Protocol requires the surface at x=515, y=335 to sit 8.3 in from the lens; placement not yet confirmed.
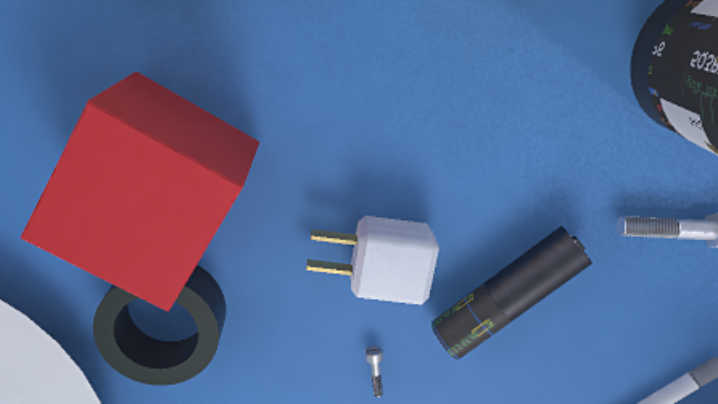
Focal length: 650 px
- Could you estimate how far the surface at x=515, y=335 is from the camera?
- 10.9 in
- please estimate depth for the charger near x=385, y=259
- 9.4 in
